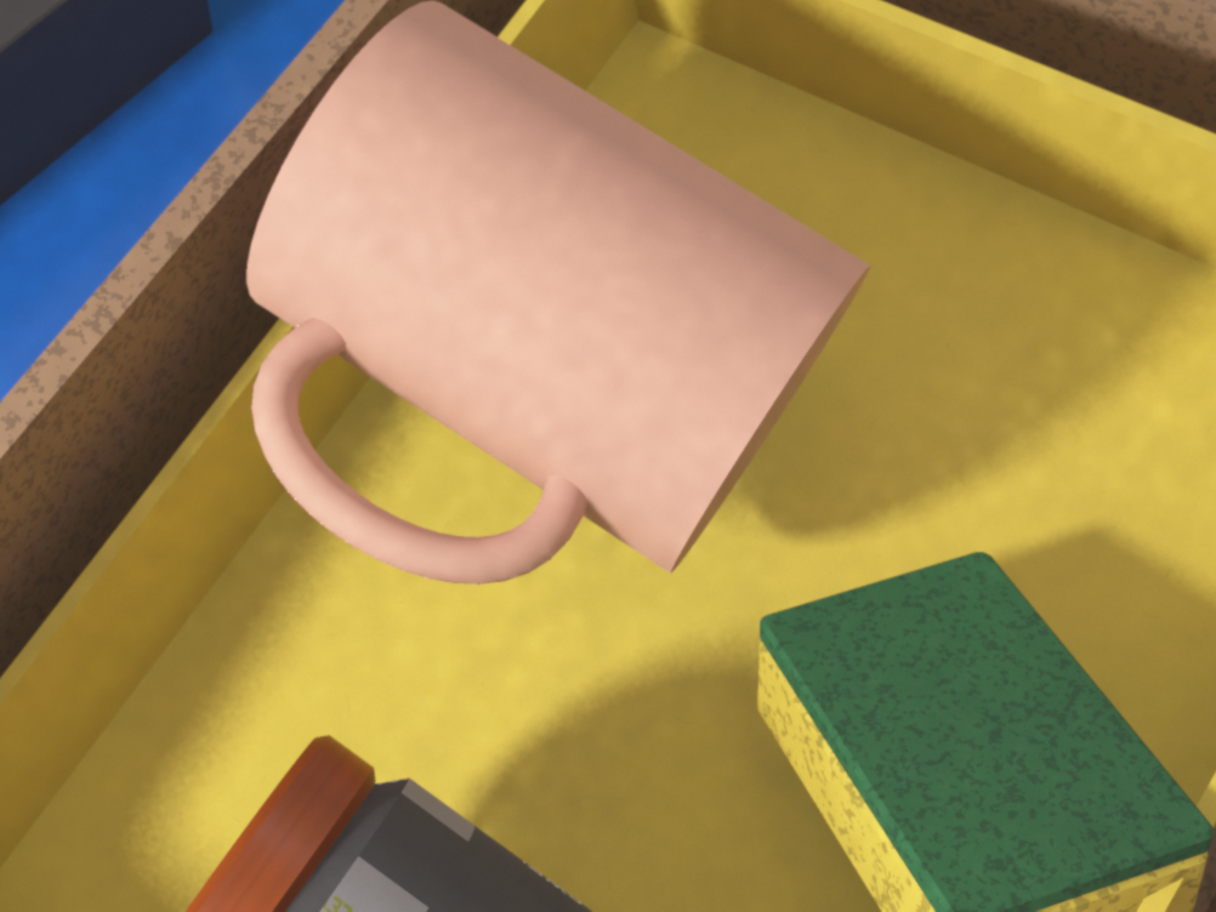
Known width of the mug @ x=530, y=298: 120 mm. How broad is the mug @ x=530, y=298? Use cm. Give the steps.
Real size = 12.0 cm (as stated)
So the width is 12.0 cm.
